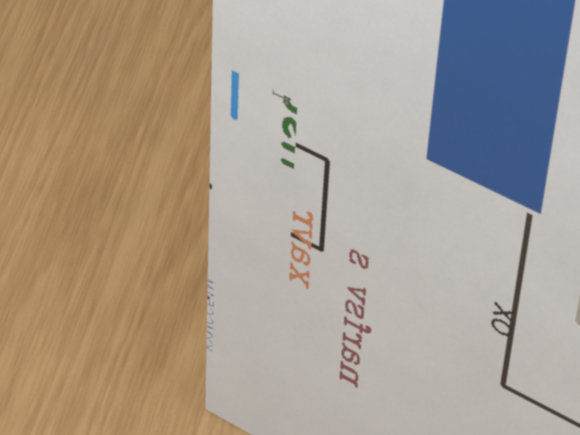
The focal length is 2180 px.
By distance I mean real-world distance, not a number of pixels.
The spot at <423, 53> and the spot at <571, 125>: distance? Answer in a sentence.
My estimate is 36 mm.
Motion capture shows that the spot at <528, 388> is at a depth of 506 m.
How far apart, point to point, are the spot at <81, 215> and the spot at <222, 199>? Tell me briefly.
Estimated: 120 mm.
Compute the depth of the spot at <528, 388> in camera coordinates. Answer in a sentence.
I think there's been a mix-up: it looks like 506 mm, not 506 m.
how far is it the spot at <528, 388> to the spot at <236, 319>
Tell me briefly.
About 88 mm, straight-line.
